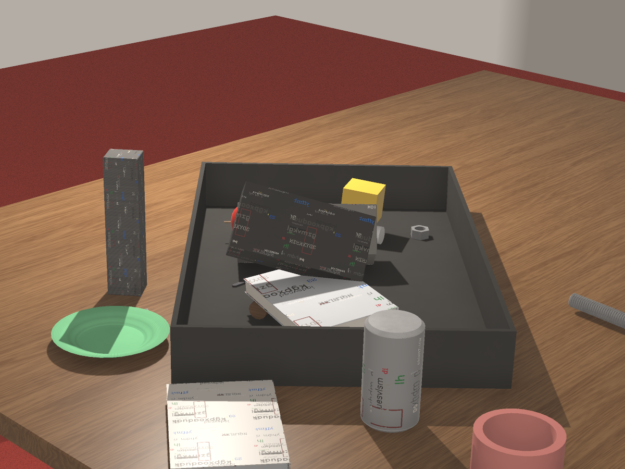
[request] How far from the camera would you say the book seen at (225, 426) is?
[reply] 1.35 meters
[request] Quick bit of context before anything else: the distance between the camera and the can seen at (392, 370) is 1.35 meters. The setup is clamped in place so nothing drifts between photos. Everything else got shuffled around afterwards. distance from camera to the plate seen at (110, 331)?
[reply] 1.59 meters
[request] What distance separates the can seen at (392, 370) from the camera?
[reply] 1.35 meters
